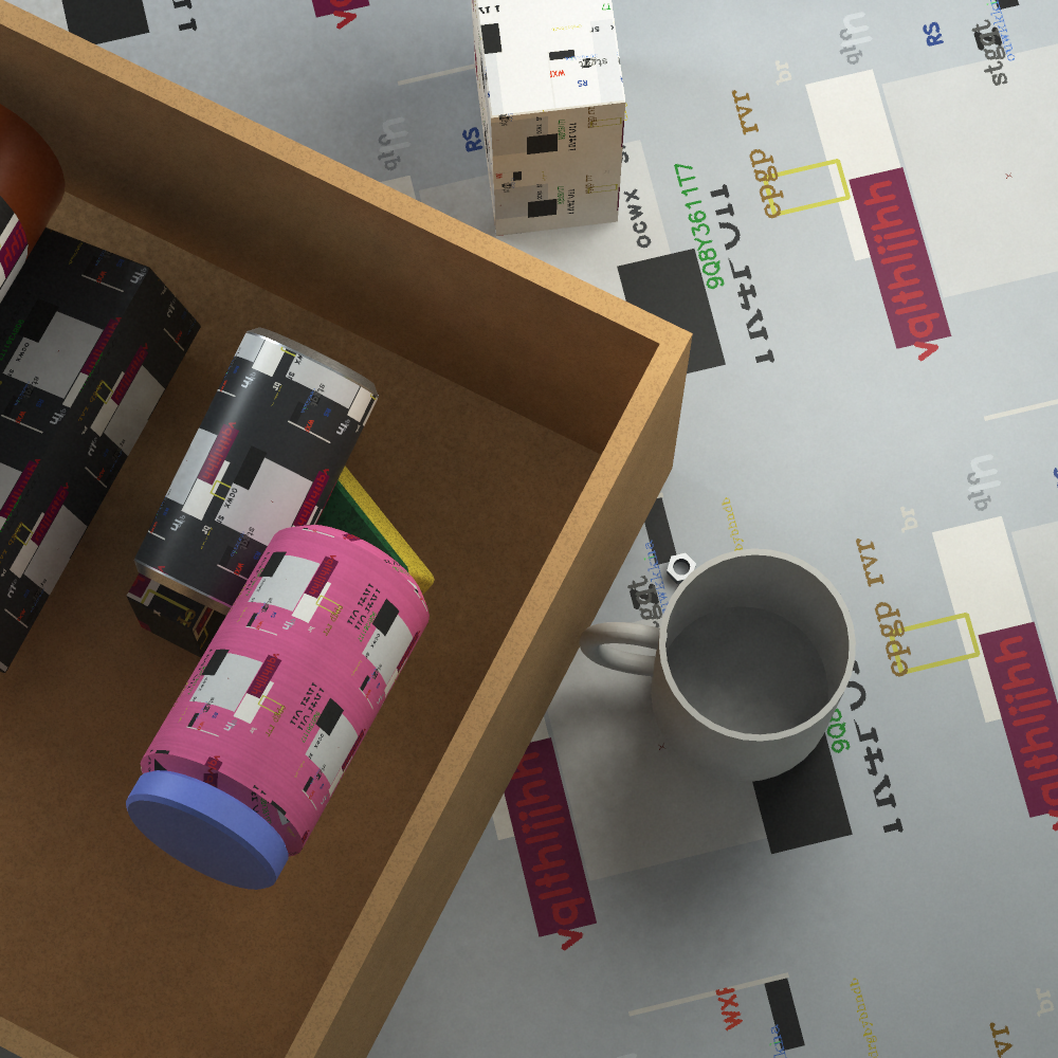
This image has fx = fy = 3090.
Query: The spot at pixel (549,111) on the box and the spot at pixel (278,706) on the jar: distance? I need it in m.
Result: around 0.3 m
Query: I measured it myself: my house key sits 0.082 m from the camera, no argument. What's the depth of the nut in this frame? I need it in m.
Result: around 1.5 m
